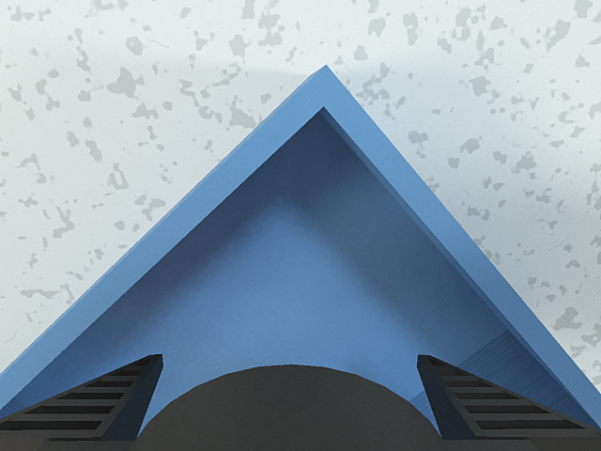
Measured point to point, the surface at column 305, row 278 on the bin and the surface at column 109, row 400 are 11.8 centimetres apart.
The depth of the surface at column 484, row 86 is 19.2 centimetres.
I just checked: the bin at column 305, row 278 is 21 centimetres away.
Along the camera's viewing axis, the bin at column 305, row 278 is 21 centimetres out.
